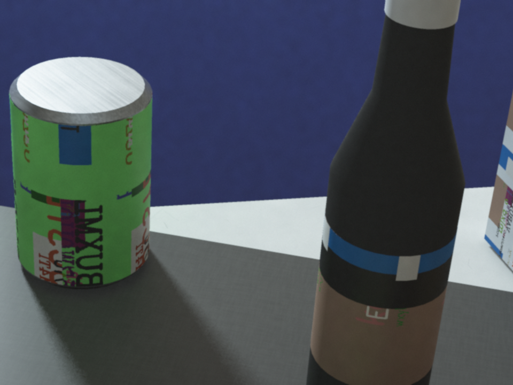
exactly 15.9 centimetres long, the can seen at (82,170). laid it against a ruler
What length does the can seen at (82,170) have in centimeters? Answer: 15.9 centimetres.
